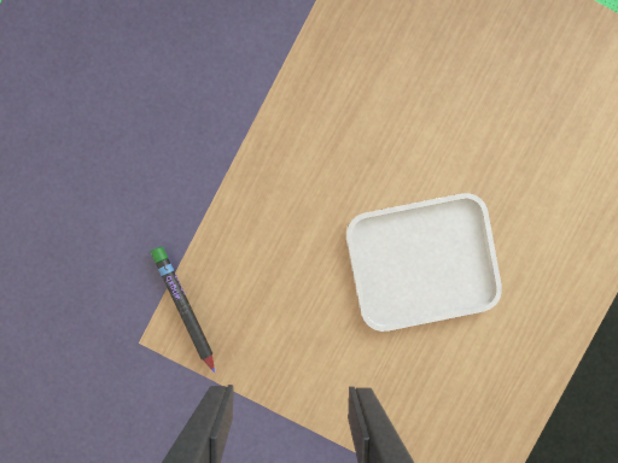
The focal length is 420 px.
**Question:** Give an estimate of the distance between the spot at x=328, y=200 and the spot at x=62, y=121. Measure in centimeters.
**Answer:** 27.5

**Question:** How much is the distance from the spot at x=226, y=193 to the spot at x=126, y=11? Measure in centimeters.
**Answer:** 20.3

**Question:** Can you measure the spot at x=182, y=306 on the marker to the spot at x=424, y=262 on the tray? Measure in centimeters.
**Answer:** 24.3

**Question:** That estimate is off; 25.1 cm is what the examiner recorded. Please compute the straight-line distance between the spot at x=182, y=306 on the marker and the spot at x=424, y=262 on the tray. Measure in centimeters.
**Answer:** 25.1

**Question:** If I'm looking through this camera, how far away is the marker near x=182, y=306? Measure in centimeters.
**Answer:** 42.8

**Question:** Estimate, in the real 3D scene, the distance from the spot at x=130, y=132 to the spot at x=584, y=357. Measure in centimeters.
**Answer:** 95.7

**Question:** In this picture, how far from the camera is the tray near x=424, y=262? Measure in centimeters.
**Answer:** 44.1

